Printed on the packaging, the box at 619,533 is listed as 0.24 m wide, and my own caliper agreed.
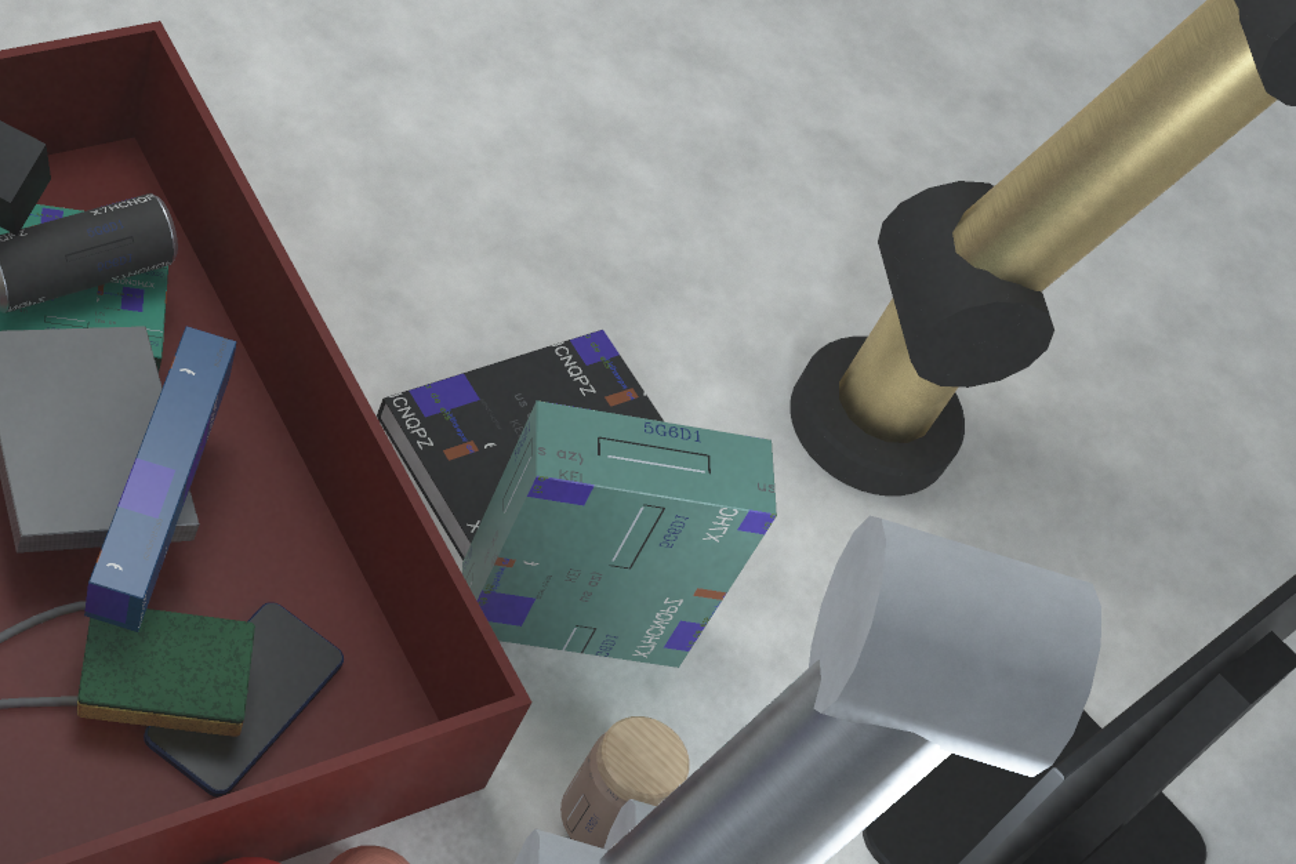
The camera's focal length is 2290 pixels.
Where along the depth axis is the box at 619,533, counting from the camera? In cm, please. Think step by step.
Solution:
Actual span = 24.0 cm (as stated)
Edges: (484, 515), (747, 559)
Apparent span = √((747 - 484)² + (559 - 515)²) = 267 px
Distance from the camera = focal length × actual span / apparent span = 2290 × 24.0 / 267 = 205.8 cm
